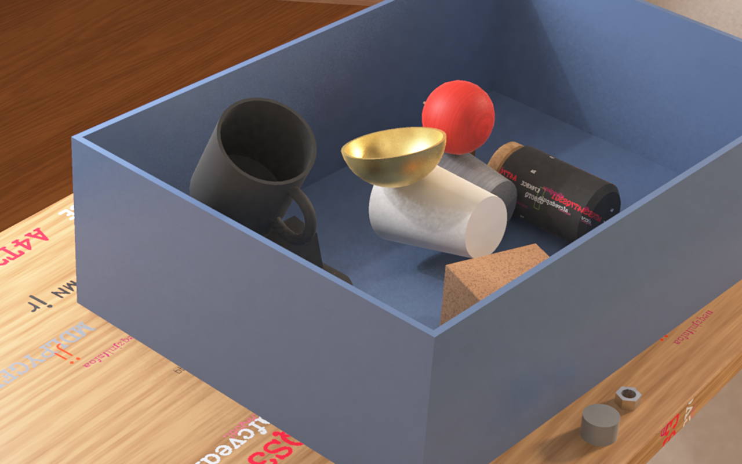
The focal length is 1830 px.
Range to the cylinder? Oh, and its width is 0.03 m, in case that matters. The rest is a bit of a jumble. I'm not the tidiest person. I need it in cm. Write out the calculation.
Physical span = 3.0 cm, as given
Edges: (581, 422), (618, 428)
Apparent span = √((618 − 581)² + (428 − 422)²) = 37 px
Distance = focal length × physical span / apparent span = 1830 × 3.0 / 37 = 148.4 cm
